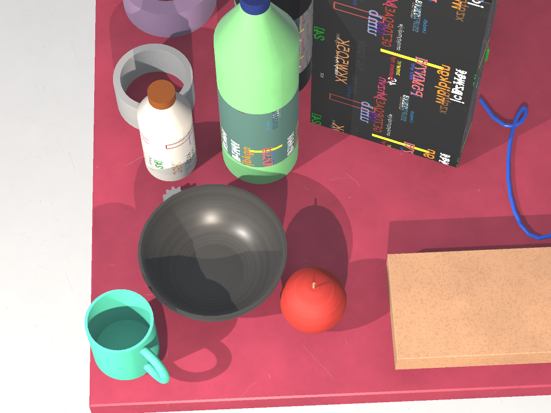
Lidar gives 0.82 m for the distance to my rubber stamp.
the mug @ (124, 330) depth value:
1.61 m
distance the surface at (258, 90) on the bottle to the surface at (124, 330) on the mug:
0.31 m
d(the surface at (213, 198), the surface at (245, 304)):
0.13 m
